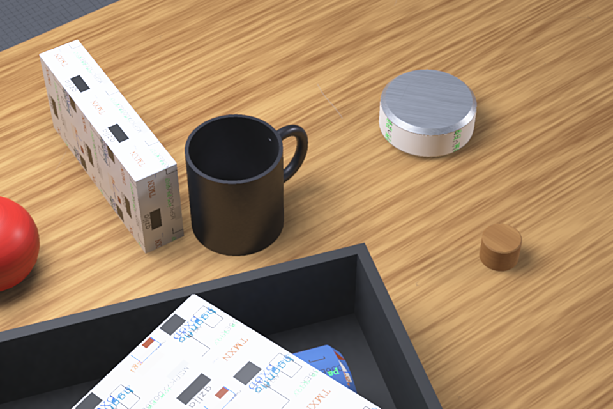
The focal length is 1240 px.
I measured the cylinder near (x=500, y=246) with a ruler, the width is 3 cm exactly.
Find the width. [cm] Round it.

The answer is 3 cm.

